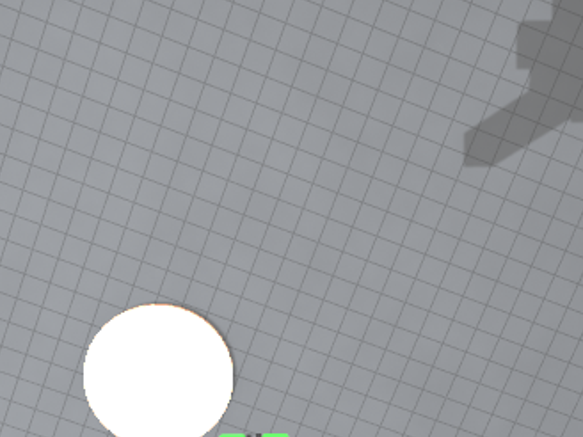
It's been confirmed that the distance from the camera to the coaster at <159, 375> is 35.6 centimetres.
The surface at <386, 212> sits 36.4 centimetres from the camera.
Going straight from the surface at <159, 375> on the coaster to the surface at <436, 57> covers 27.3 centimetres.
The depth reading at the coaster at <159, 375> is 35.6 centimetres.
